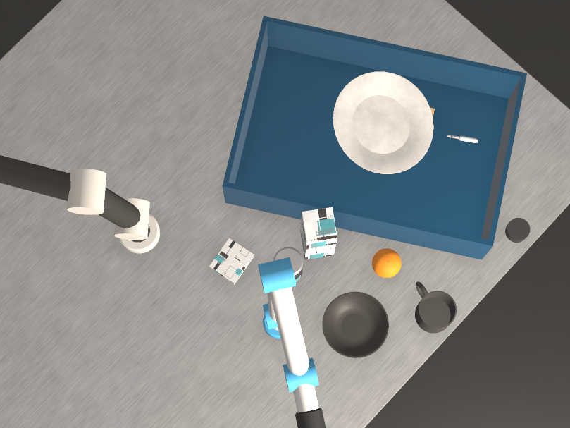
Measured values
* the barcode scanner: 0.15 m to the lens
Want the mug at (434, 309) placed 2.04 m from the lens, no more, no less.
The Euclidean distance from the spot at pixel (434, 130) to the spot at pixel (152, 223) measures 0.69 m.
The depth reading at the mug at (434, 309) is 3.07 m.
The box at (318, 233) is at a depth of 2.89 m.
